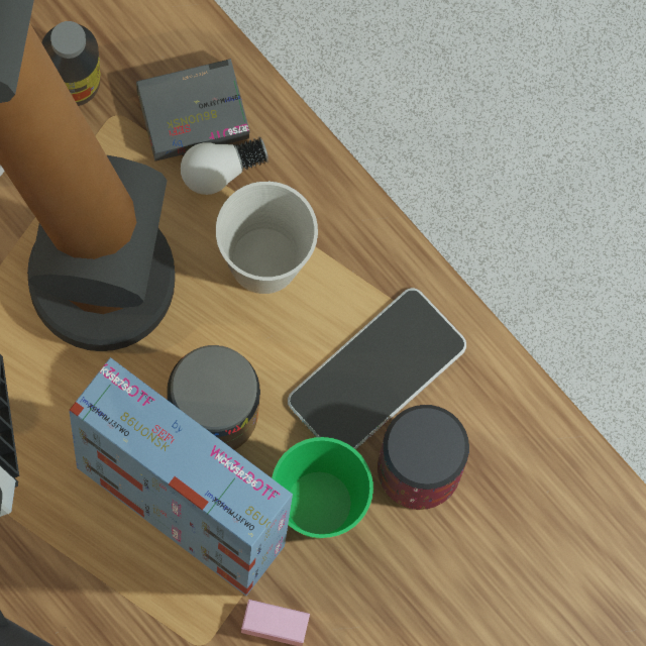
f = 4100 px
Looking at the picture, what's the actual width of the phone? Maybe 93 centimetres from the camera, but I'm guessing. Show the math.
Depth ≈ 362.2 cm
Edges: (348, 341), (405, 405)
Span in the image = √((405 − 348)² + (405 − 341)²) = 86 px
Physical span = depth × span in the image / focal length = 362.2 × 86 / 4100 = 7.6 cm
